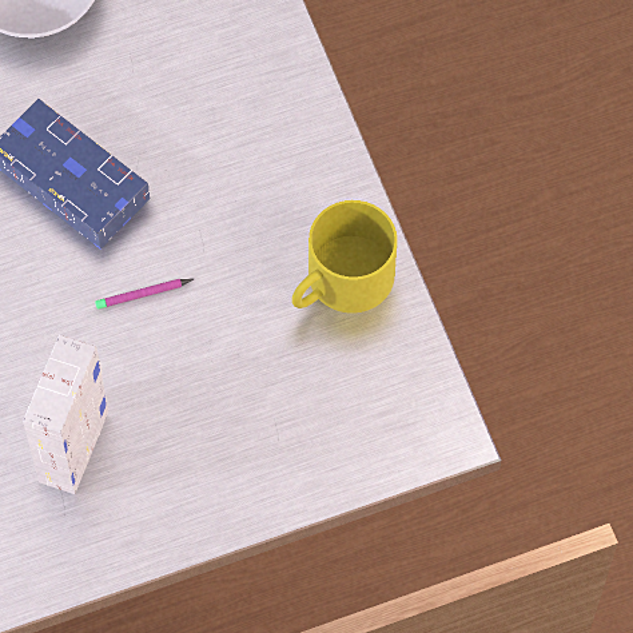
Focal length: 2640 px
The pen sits 9ft from the camera.
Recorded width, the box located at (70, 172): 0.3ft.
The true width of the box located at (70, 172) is 0.3ft.
